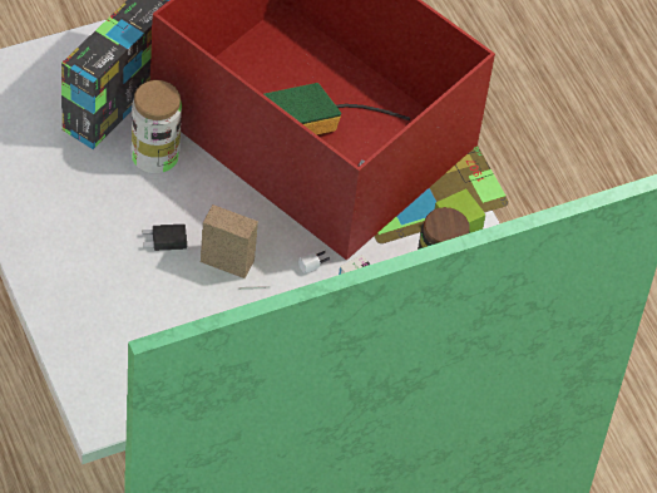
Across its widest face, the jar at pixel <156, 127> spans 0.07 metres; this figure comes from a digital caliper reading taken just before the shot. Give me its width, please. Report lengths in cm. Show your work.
True span ≈ 7.0 cm, as given
Answer: 7.0 cm
